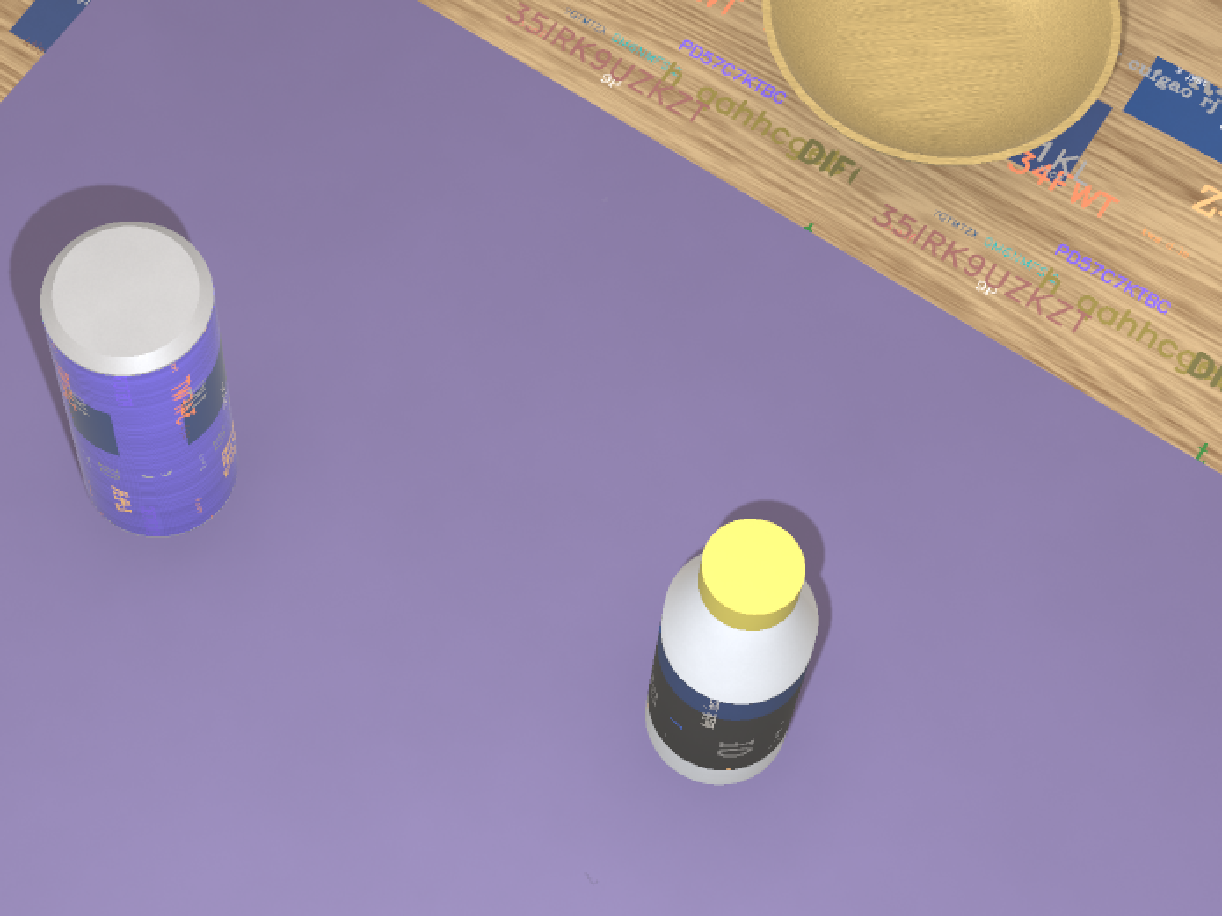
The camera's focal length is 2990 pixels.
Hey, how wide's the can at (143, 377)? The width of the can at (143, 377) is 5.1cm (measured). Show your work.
Actual span ≈ 5.1 cm (from the question)
Answer: 5.1 cm
